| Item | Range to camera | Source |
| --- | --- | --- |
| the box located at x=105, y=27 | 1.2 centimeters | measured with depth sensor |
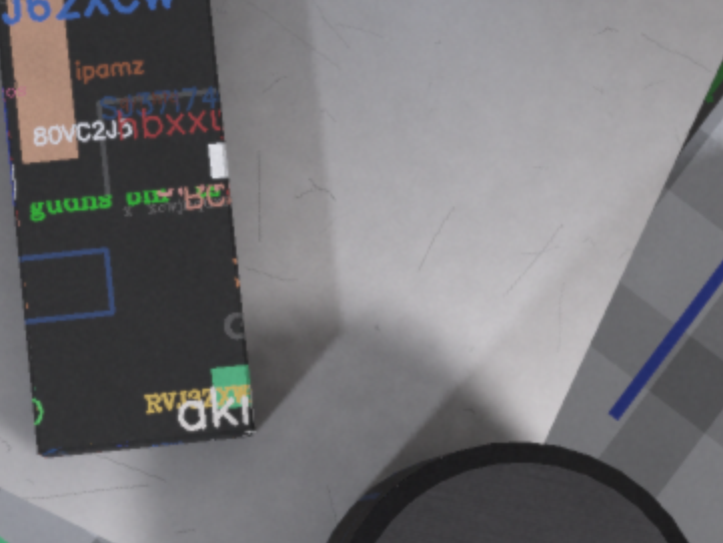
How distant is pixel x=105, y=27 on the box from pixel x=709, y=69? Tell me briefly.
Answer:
Roughly 14.3 centimeters.
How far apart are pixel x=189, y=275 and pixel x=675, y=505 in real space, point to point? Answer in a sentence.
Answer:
I get 12.7 centimeters.
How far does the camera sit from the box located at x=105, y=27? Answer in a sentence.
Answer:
Roughly 65.3 centimeters. The 1.2 centimeters figure must have the wrong number or unit.
